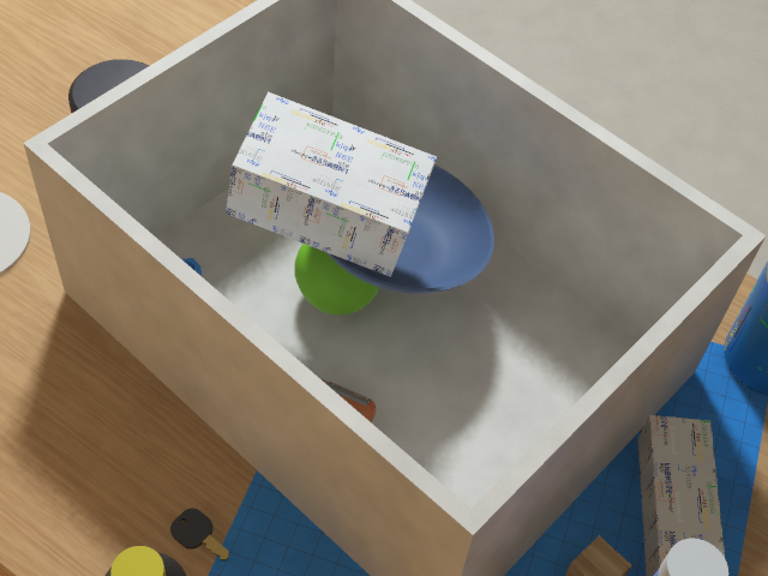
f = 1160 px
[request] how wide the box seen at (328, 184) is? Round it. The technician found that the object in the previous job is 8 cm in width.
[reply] approximately 12 cm
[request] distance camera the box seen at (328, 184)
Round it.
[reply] approximately 76 cm
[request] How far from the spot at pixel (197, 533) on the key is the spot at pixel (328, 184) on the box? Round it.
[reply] approximately 26 cm
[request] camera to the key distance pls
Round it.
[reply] approximately 80 cm
